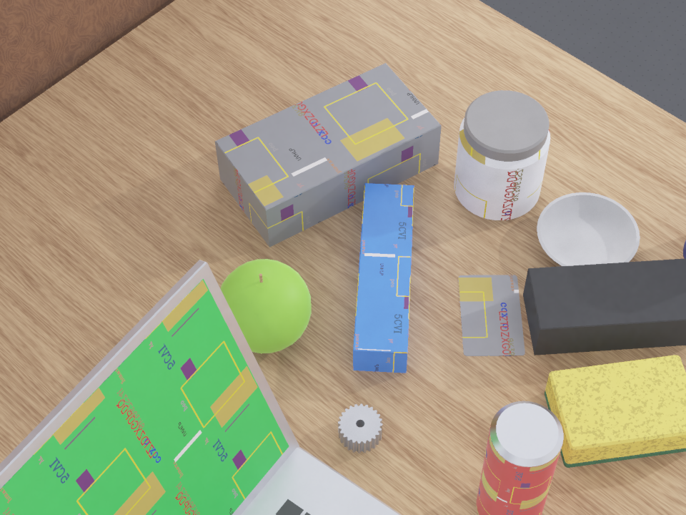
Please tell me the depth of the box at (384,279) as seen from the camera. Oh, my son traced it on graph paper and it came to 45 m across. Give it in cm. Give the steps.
45 m can't be right, so I'll go by the picture.
Real size: about 4.5 cm
Edge pixels: (358, 276), (409, 279)
Apparent size = sqrt((409 - 358)^2 + (279 - 276)^2) = 51 px
Focal length: about 1230 px
Distance = focal length * real size / apparent size = 1230 * 4.5 / 51 = 108.5 cm
